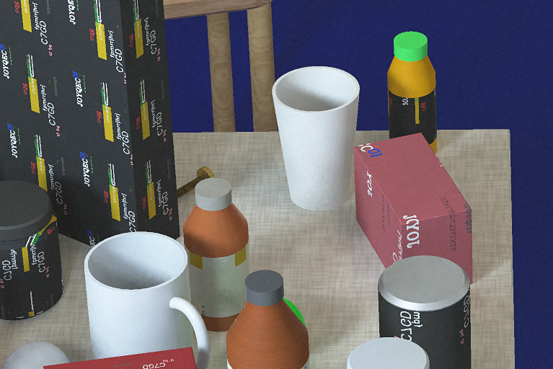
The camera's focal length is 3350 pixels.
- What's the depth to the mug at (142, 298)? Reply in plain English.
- Depth: 8.8 feet.
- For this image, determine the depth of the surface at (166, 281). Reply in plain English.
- Around 9.1 feet.
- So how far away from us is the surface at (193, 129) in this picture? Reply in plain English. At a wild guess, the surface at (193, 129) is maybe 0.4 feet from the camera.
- Depth: 14.5 feet.
